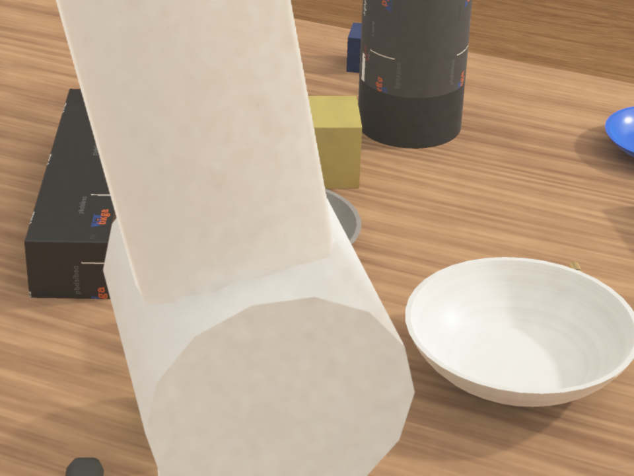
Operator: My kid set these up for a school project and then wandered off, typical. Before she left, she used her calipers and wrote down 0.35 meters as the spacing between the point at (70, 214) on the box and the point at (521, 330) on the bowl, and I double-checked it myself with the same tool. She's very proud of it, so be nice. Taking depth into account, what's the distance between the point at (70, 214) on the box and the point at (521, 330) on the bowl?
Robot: 0.35 meters.
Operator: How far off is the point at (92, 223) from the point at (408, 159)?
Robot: About 0.328 meters.
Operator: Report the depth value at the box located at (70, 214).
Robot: About 1.134 meters.
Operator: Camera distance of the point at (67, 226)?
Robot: About 1.119 meters.
